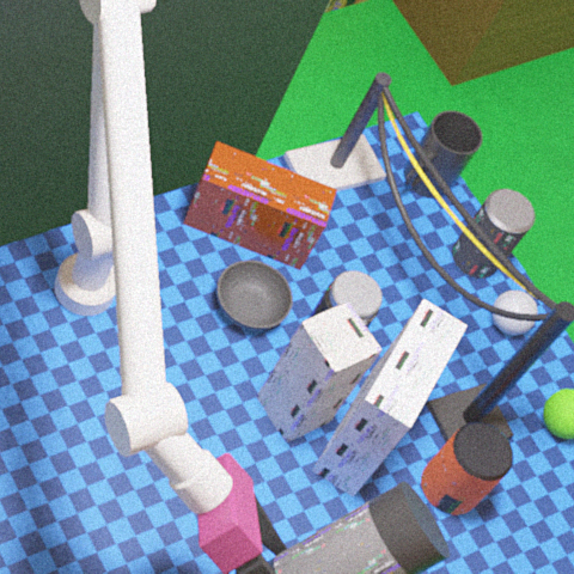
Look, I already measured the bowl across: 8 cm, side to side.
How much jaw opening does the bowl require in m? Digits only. 0.08
